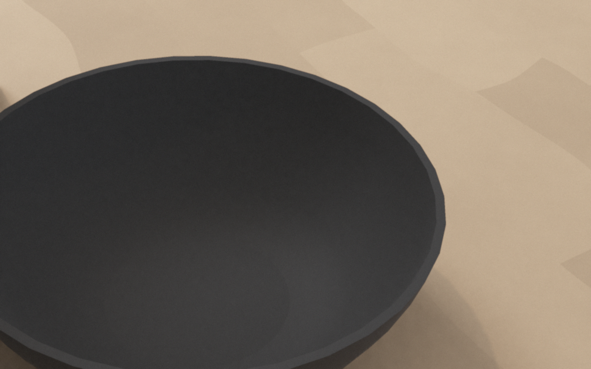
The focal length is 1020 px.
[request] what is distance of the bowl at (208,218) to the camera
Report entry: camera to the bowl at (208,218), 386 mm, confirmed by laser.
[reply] 386 mm
